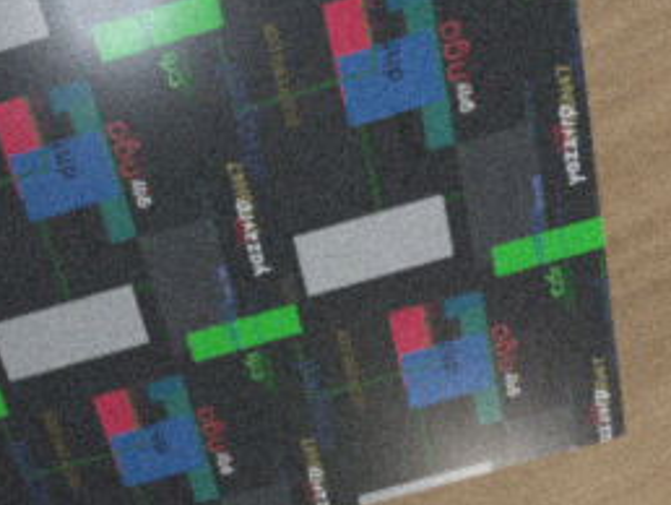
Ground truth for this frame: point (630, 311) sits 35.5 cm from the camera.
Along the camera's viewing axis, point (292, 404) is 30.3 cm out.
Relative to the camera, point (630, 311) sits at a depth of 35.5 cm.
